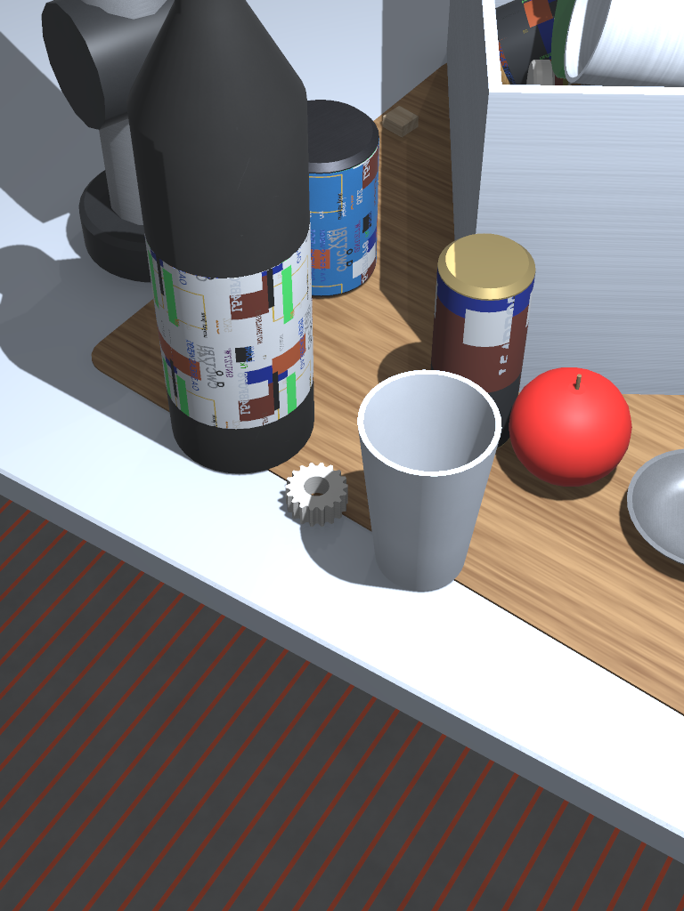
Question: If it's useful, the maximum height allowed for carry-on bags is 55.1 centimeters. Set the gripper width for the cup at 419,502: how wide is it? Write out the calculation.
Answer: Distance ≈ 70.5 cm
Edge pixels: (363, 462), (483, 496)
Apparent span = sqrt((483 - 363)^2 + (496 - 462)^2) = 125 px
Focal length ≈ 1380 px
True span = distance * apparent span / focal length = 70.5 * 125 / 1380 = 6.4 cm
